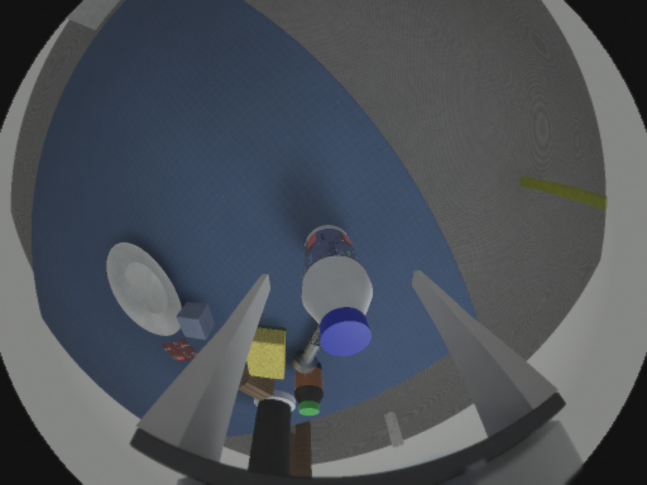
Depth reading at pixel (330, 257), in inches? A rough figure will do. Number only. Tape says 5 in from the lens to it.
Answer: 5
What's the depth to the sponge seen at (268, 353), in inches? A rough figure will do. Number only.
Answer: 8
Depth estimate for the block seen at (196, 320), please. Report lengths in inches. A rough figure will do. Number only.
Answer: 7
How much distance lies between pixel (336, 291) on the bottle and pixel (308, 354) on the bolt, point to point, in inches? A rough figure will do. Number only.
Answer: 6
